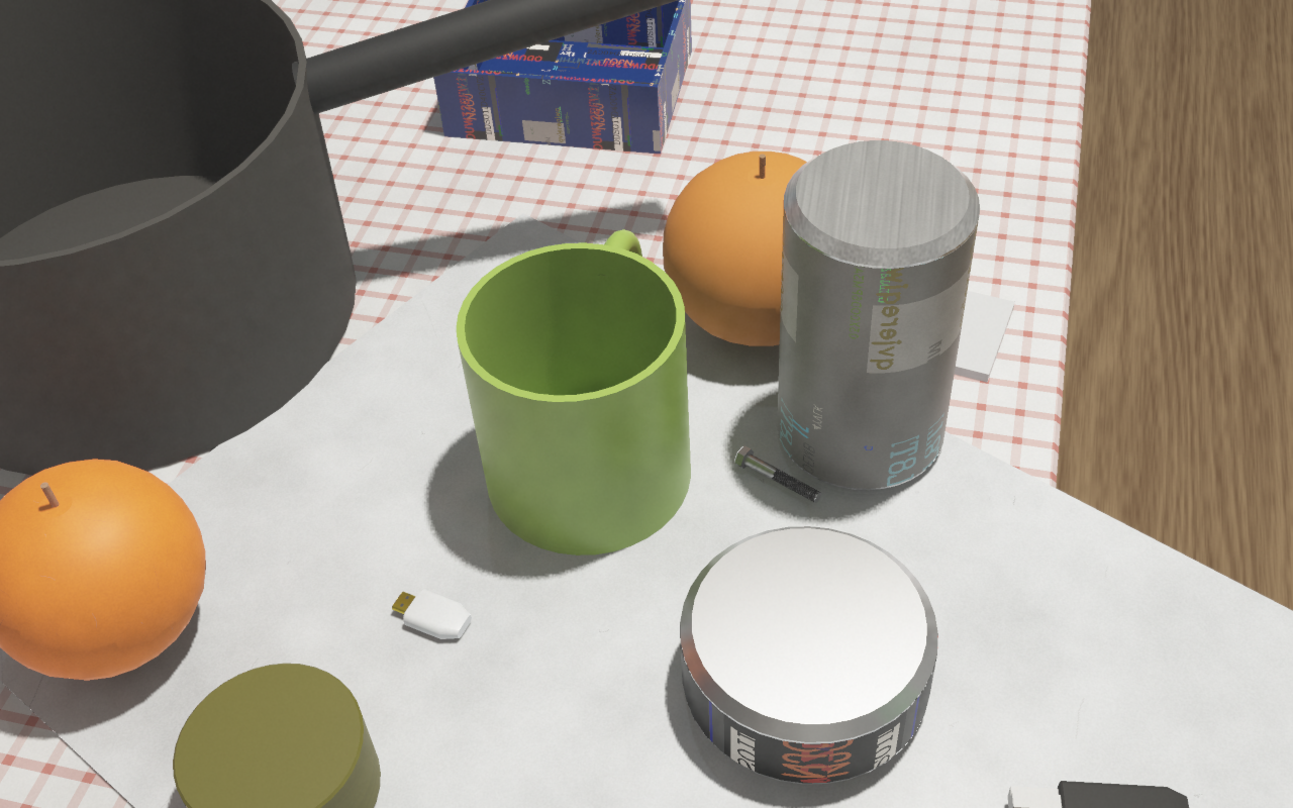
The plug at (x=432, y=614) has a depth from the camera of 51.1 centimetres.
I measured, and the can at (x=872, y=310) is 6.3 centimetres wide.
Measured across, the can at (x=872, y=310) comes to 6.3 centimetres.
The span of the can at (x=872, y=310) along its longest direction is 13.2 centimetres.
